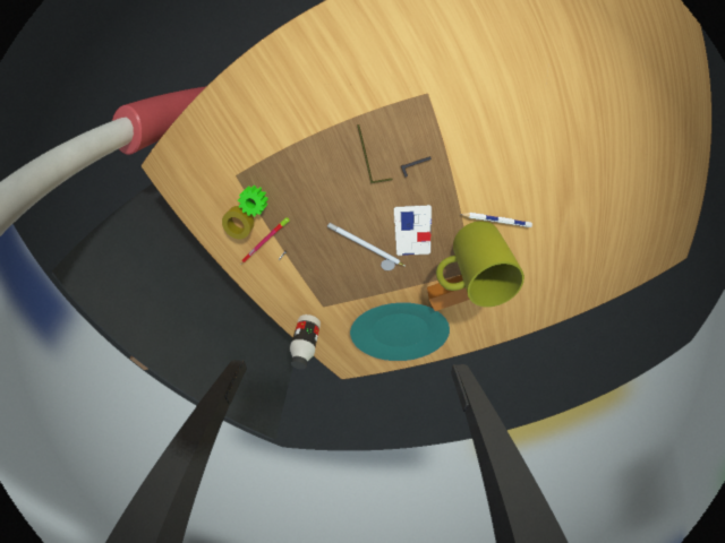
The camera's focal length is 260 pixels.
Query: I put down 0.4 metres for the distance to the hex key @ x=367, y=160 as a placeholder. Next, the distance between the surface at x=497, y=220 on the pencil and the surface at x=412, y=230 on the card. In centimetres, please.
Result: 13.3 centimeters
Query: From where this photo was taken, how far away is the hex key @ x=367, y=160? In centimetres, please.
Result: 31.8 centimeters
